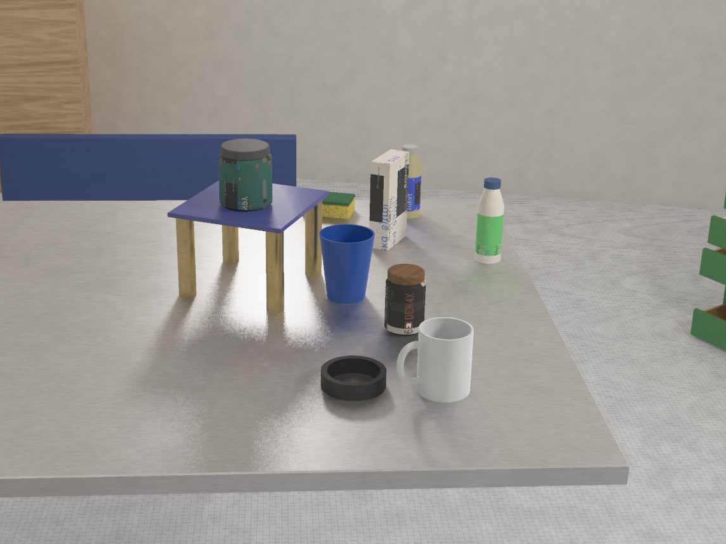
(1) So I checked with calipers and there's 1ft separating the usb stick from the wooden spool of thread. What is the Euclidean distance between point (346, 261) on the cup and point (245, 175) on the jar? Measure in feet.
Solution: About 0.7ft, straight-line.
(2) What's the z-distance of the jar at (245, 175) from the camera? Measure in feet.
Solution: That's 6.1ft.
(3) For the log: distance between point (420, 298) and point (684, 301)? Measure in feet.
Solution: Straight line: 6.3ft.
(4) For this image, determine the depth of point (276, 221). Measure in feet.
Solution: 6.1ft from the camera.
